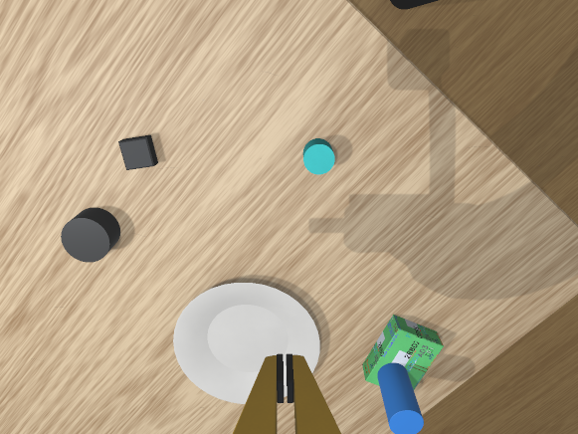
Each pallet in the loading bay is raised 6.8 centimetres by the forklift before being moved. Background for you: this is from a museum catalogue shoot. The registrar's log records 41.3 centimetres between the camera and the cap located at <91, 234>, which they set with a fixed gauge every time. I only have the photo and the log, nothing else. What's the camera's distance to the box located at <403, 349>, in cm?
The depth is 45.7 centimetres.

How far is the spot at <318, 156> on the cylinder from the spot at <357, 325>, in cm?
It comes to 19.7 centimetres.

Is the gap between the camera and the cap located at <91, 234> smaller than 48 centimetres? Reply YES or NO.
YES

